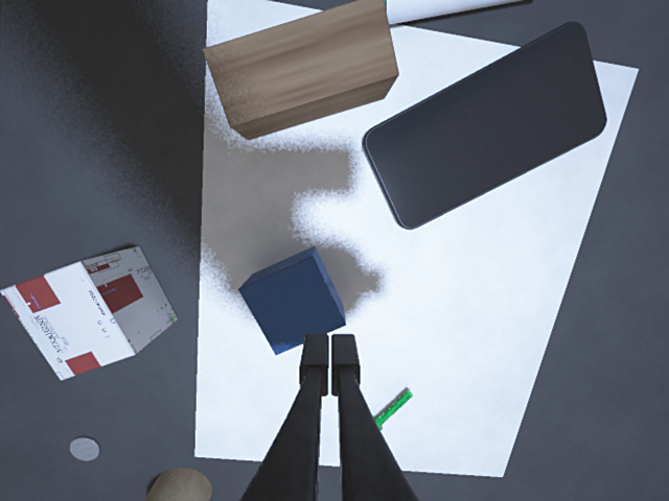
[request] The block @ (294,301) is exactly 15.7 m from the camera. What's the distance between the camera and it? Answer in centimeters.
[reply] 15.7 m can't be right. It looks like about 15.7 cm.
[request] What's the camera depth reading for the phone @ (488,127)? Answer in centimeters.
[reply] about 16.5 cm
